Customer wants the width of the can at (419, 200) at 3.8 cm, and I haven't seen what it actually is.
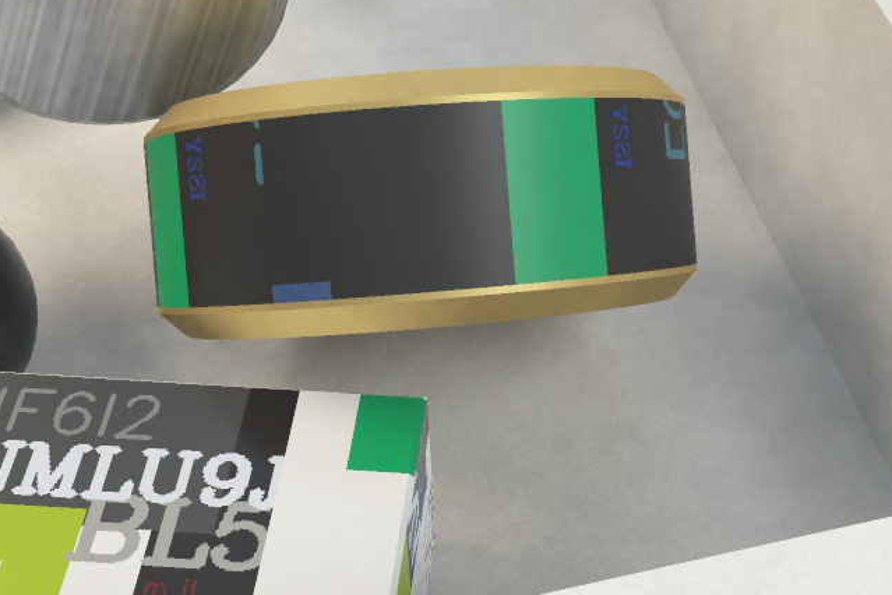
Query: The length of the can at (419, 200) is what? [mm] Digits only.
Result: 81
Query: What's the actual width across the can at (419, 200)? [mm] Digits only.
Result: 35
